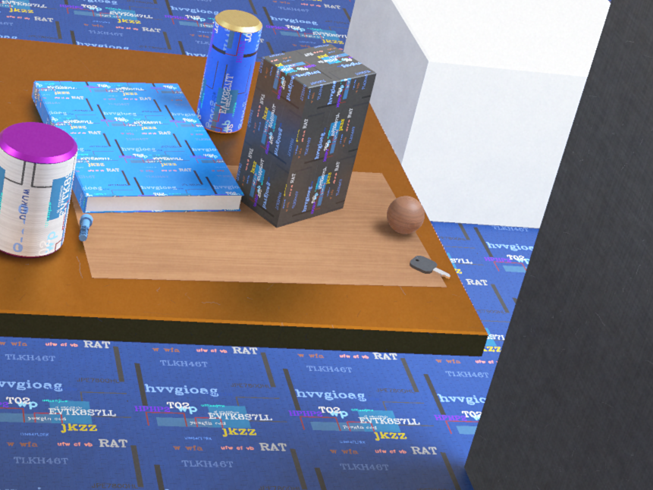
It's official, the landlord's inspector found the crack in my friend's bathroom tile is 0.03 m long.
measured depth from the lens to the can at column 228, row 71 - 1.78 m
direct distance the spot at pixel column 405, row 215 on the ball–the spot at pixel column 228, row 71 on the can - 0.26 m
